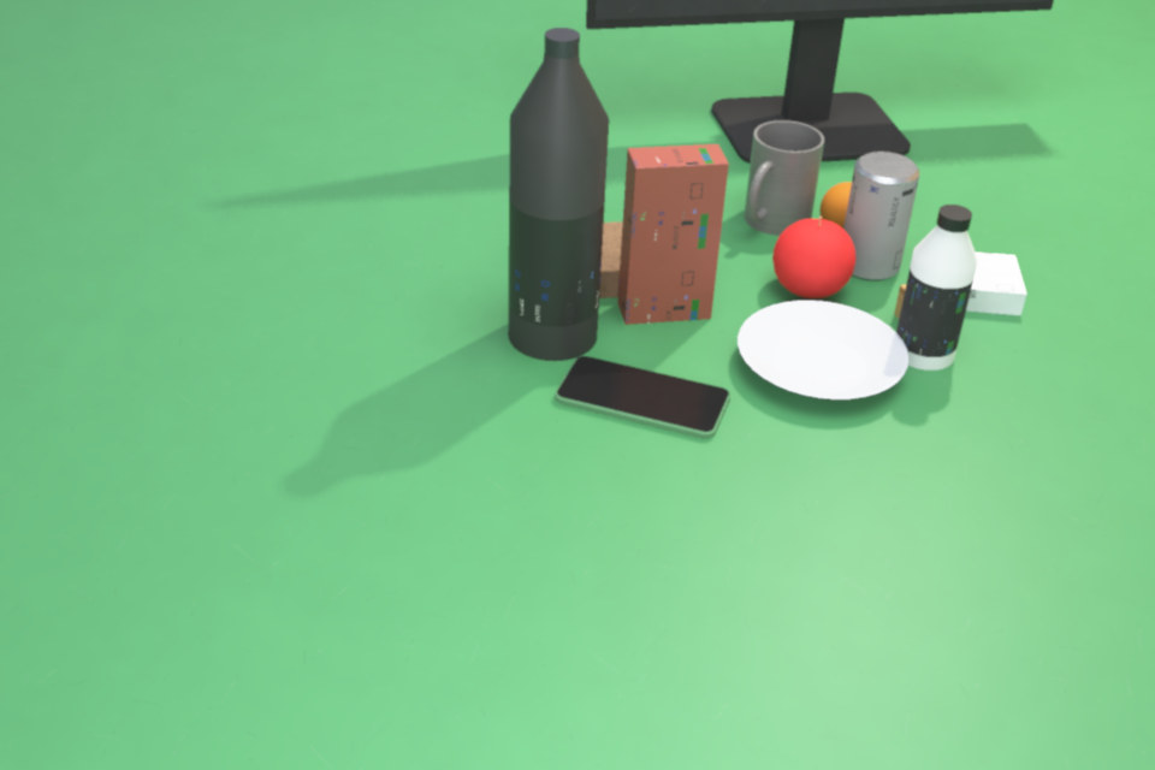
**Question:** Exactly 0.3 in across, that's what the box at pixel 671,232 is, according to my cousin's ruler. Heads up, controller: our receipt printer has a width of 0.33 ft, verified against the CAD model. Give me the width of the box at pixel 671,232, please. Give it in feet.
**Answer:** 0.3 in can't be right. It looks like about 0.3 ft.

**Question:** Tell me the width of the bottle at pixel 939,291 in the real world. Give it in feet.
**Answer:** approx. 0.2 ft

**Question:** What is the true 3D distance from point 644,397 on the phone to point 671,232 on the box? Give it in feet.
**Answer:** approx. 0.6 ft

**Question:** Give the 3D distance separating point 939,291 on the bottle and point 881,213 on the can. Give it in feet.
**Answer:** approx. 0.5 ft

